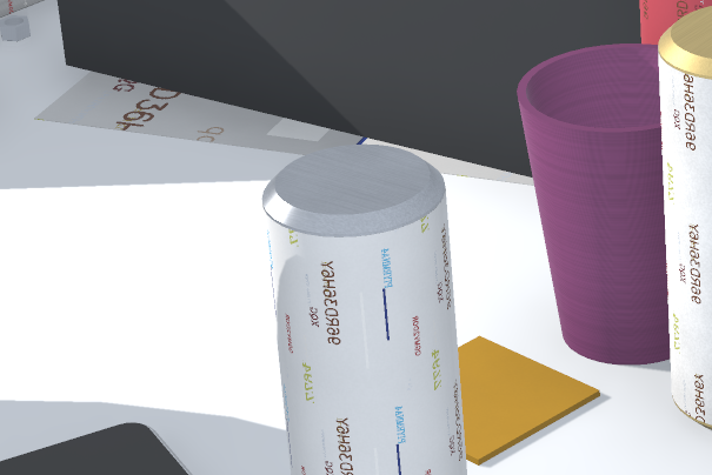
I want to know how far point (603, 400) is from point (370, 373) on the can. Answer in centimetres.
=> 16.1
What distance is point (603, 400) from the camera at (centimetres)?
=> 98.6
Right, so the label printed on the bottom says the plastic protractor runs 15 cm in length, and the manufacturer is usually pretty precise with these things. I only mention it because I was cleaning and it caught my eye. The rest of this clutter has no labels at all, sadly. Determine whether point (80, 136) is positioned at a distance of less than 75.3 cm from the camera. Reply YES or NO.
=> NO
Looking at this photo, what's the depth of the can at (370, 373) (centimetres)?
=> 84.6
